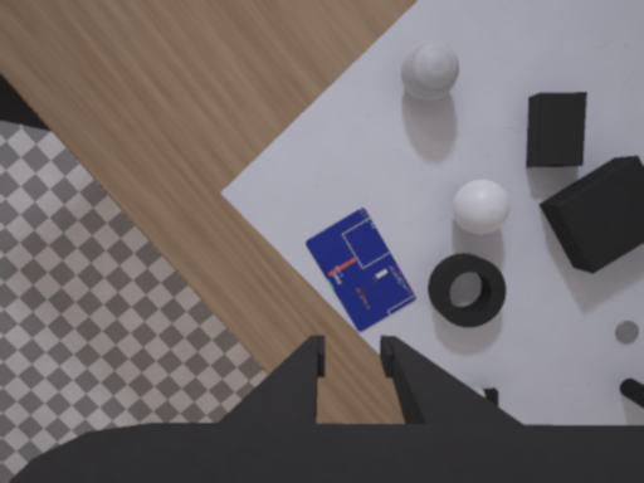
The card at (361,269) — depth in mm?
342 mm.

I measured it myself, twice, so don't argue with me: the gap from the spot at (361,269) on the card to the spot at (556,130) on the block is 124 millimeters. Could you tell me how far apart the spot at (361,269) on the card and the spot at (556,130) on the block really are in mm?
124 mm.

